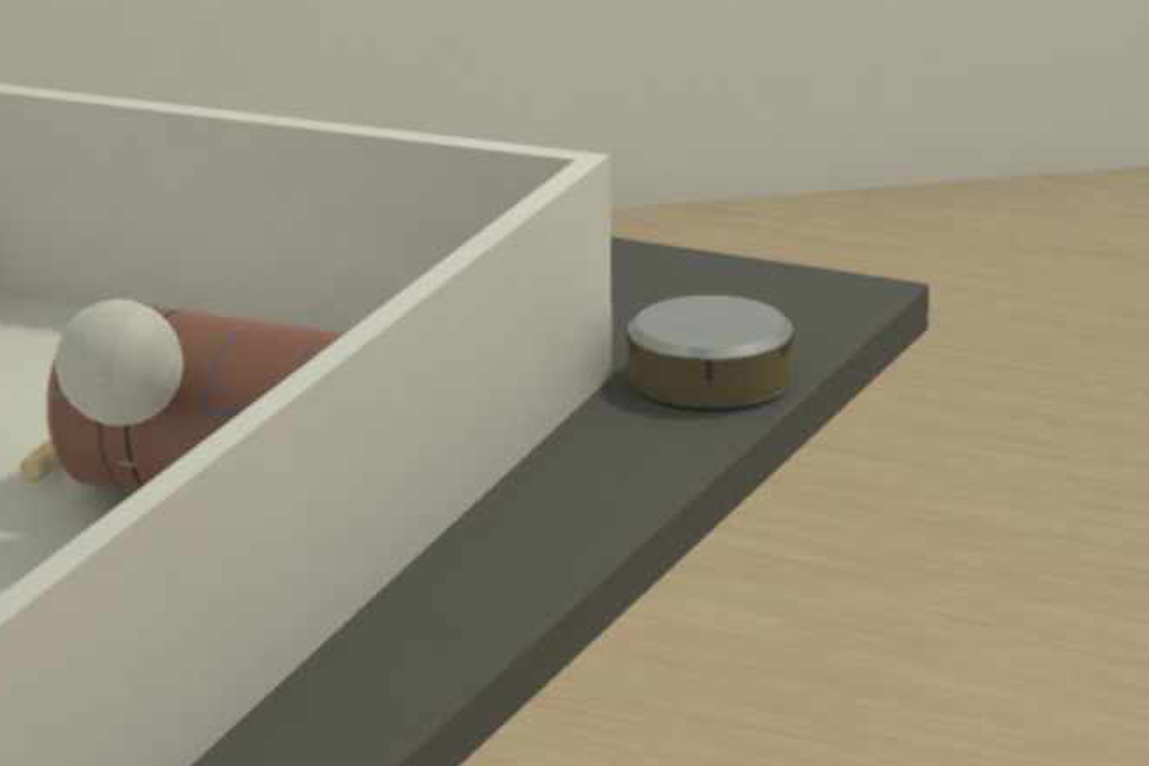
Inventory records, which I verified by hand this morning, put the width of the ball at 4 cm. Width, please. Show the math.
Real span ≈ 4.0 cm (your figure)
So the width is 4.0 cm.
